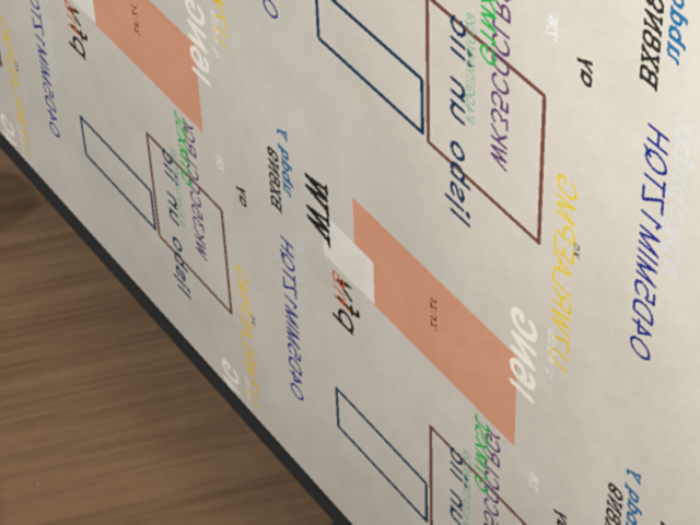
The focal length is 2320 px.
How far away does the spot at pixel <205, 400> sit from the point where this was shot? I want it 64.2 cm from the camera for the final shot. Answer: 91.2 cm
